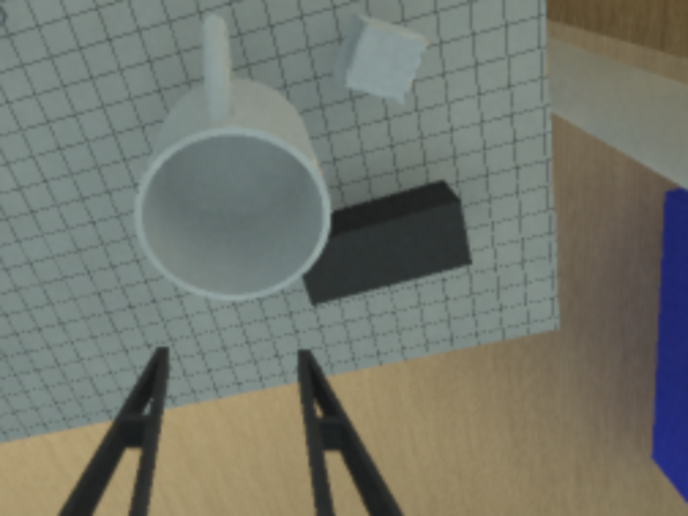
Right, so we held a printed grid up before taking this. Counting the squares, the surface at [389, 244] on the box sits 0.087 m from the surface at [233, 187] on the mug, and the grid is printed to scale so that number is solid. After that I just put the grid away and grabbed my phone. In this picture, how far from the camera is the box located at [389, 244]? The camera sees the box located at [389, 244] at a depth of 0.295 m.
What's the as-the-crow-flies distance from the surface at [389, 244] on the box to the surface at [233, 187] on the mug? The direct distance between the surface at [389, 244] on the box and the surface at [233, 187] on the mug works out to 0.087 m.
